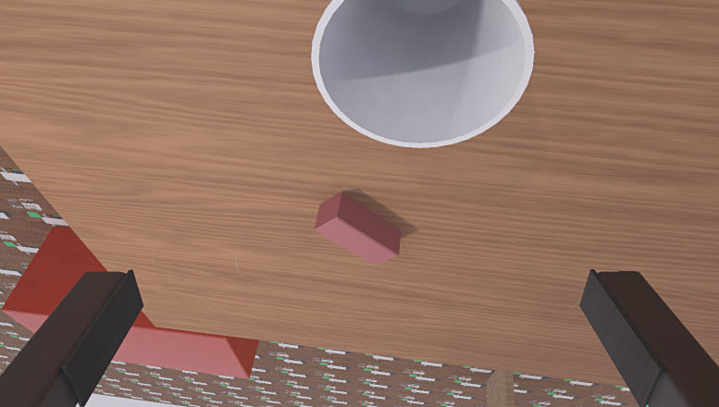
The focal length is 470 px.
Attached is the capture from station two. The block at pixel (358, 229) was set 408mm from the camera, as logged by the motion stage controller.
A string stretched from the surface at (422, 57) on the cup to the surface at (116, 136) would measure 279mm.
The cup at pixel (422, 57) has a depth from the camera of 251mm.
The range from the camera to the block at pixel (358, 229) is 408mm.
